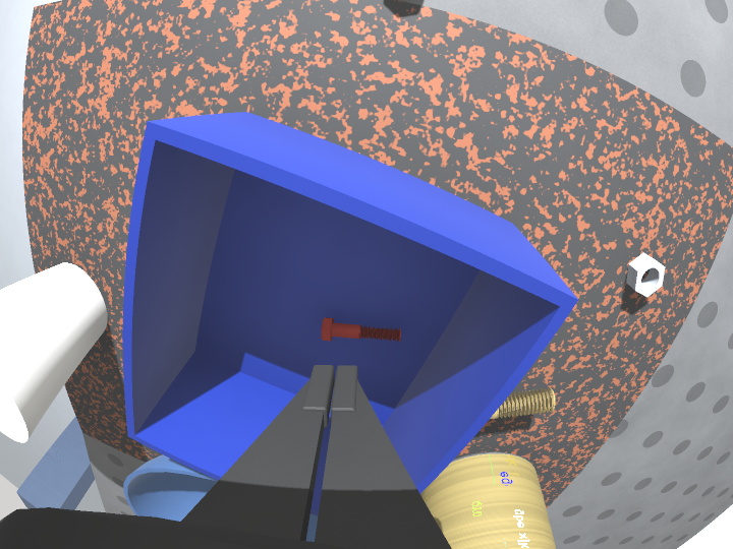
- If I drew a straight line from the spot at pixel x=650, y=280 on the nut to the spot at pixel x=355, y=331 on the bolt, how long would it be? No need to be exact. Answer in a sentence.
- I'd say 5 inches.
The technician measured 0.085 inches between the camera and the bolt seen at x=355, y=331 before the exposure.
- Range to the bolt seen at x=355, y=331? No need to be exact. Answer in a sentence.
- 0.085 inches can't be right. It looks like about 6 inches.
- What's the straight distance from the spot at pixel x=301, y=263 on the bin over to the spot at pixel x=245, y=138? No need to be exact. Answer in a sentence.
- They're about 3 inches apart.
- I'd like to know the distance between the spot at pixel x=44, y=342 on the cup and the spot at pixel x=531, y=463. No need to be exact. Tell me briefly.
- Roughly 11 inches.
